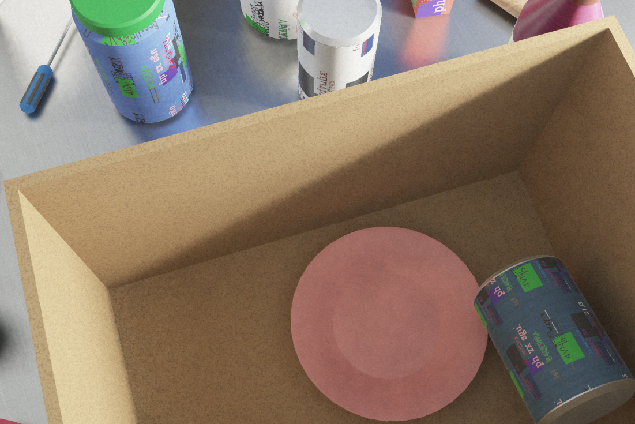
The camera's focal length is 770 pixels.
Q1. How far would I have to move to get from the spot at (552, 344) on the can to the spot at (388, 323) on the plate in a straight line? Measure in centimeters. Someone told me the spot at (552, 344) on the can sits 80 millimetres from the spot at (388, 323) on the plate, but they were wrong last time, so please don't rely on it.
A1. 14.2

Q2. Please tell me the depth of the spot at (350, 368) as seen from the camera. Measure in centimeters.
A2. 61.2

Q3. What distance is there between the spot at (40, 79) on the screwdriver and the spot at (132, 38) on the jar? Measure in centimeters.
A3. 16.5

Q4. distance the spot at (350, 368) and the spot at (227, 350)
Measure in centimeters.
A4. 10

